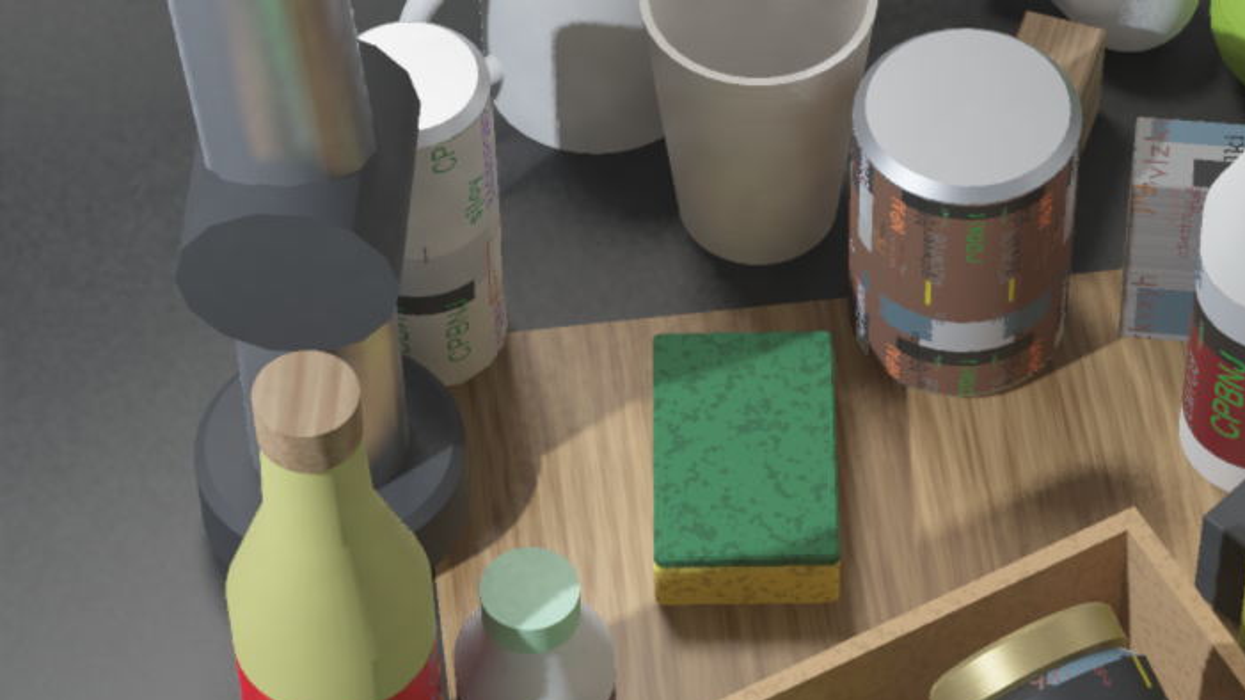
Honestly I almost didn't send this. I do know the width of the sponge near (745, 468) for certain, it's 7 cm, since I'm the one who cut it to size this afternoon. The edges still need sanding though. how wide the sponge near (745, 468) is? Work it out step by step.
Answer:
True span ≈ 7.0 cm (from the question)
No estimate is needed, so the answer is 7.0 cm.
